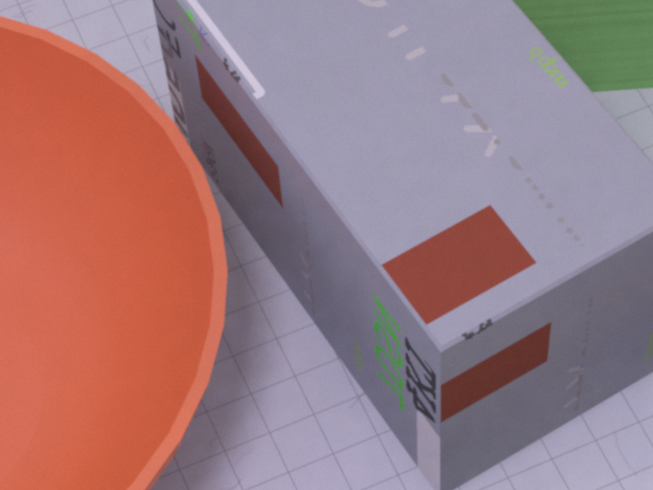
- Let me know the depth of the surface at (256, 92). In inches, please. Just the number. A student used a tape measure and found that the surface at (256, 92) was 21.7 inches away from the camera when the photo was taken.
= 21.7
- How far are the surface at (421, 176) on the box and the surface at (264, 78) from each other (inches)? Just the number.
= 2.1
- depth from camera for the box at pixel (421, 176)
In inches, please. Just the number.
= 21
